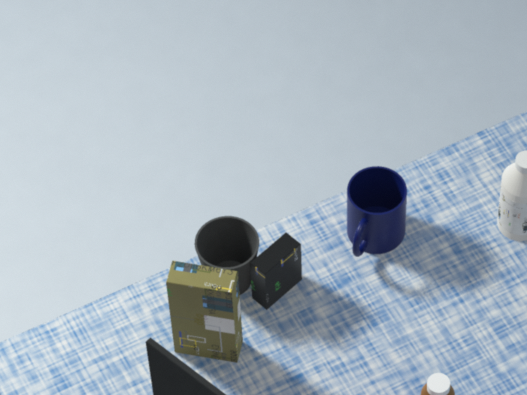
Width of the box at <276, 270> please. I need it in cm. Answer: 9 centimeters
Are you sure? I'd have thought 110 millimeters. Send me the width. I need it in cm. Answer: 9 centimeters
